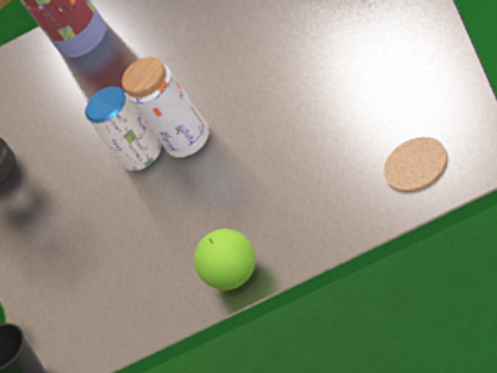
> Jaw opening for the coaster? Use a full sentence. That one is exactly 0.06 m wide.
The width of the coaster is 0.06 m.
